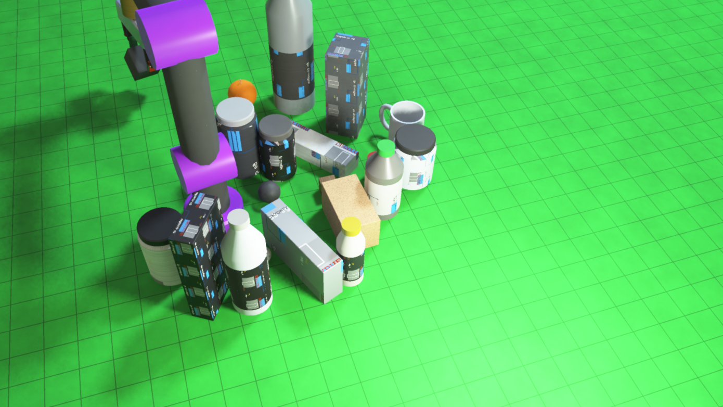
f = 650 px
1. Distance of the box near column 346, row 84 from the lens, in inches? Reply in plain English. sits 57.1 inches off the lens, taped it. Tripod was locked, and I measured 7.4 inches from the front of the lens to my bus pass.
It's 57.1 inches.
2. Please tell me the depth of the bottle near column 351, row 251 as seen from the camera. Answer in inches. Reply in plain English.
That's 47.2 inches.
